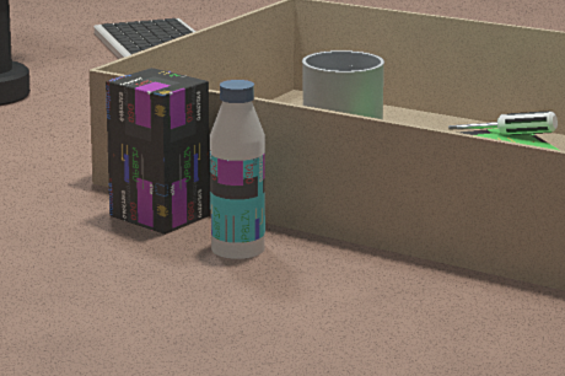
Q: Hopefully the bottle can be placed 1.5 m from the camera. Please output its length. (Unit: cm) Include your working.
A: Depth ≈ 125.7 cm
Edges: (237, 80), (237, 258)
Size in the image = 258 − 80 = 178 px
Focal length ≈ 1430 px
Real size = depth × size in the image ÷ focal length = 125.7 × 178 ÷ 1430 = 15.6 cm
